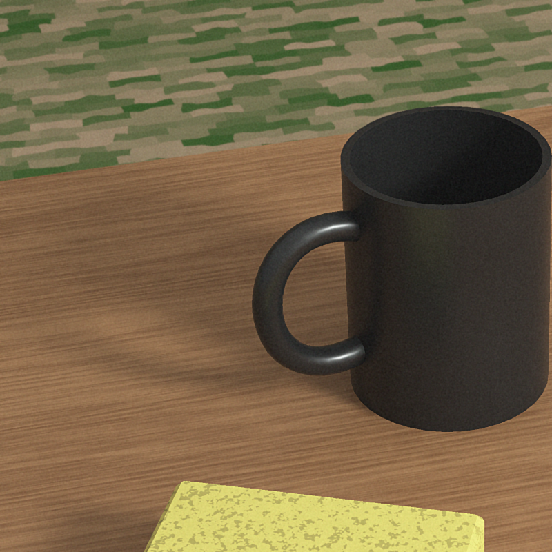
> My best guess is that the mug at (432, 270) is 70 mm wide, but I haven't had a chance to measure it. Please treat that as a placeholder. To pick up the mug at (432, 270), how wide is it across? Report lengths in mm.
~97 mm.
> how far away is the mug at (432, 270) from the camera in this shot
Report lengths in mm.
~677 mm.
